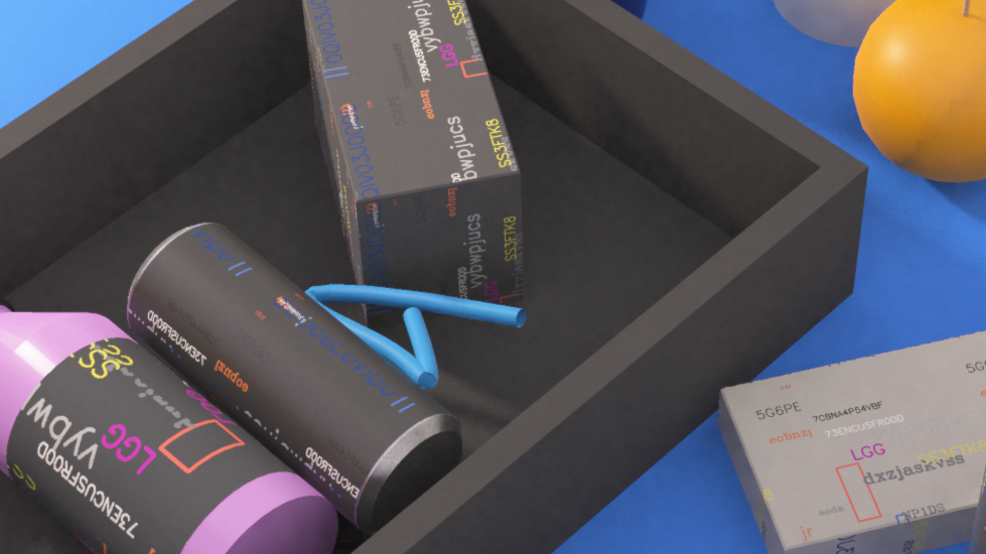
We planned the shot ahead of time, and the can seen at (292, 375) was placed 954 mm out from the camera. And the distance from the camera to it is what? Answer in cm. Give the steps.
Distance from the camera = 95.4 cm, as given
Answer: 95.4 cm
